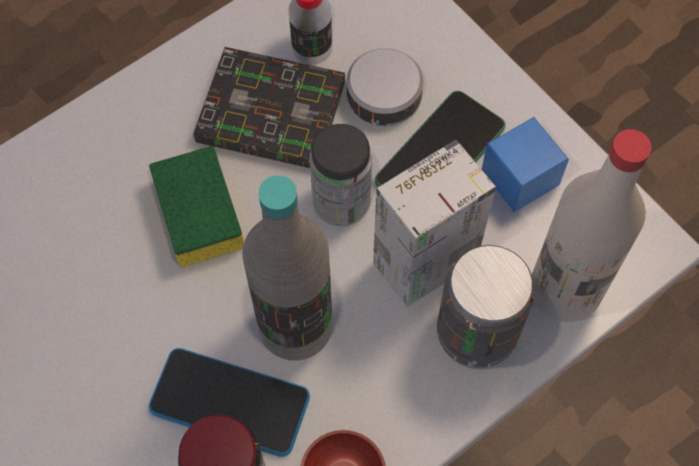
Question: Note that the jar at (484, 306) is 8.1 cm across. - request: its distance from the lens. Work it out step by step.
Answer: Real size ~ 8.1 cm (as stated)
Endpoints: (443, 289), (525, 322)
Apparent size = sqrt((525 - 443)**2 + (322 - 289)**2) = 88 px
Focal length ~ 1110 px
Distance = focal length * real size / apparent size = 1110 * 8.1 / 88 = 102.2 cm
